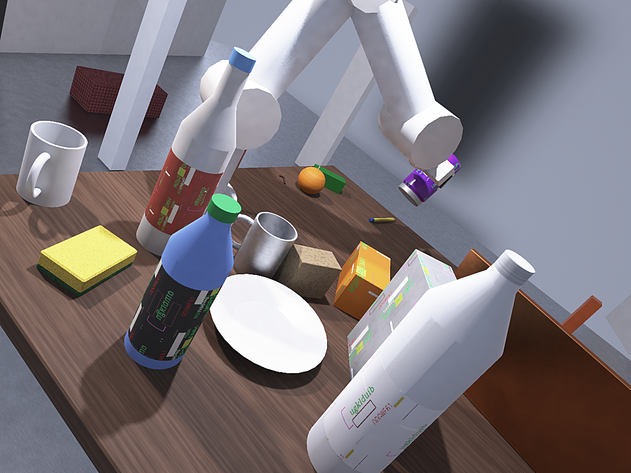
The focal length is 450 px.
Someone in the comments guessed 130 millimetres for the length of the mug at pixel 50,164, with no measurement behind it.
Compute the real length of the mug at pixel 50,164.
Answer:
It measures roughly 114 millimetres.
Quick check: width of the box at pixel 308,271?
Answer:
Close to 90 millimetres.
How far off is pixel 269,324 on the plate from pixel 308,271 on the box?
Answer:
I'd say 111 millimetres.
